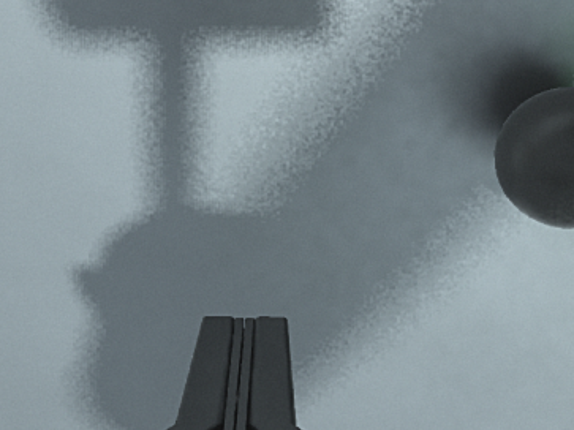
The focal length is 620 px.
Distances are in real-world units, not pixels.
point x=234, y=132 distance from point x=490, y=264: 106 mm
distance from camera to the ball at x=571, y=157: 155 mm
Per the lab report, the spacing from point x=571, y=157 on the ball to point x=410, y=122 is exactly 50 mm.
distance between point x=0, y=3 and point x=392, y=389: 209 mm
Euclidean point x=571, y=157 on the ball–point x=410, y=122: 50 mm
